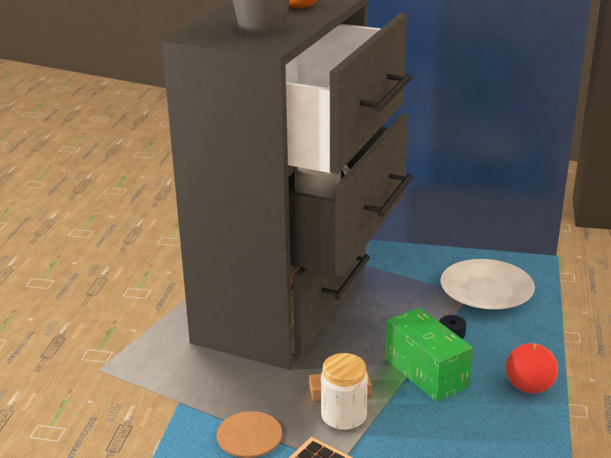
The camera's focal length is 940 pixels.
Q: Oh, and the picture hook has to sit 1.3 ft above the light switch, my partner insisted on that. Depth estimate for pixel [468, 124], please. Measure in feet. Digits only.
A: 6
